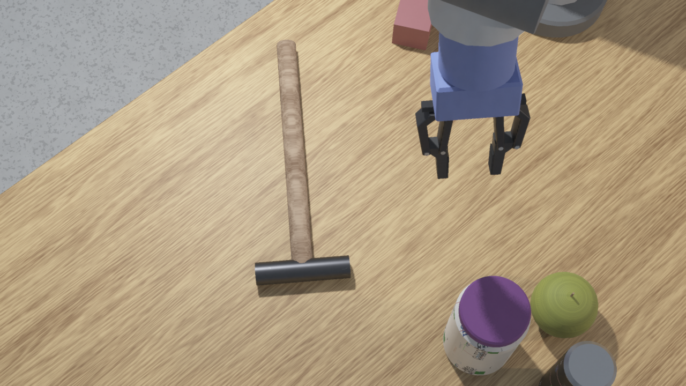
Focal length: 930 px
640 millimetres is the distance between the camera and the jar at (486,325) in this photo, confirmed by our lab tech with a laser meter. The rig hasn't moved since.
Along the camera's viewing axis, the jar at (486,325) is 640 millimetres out.
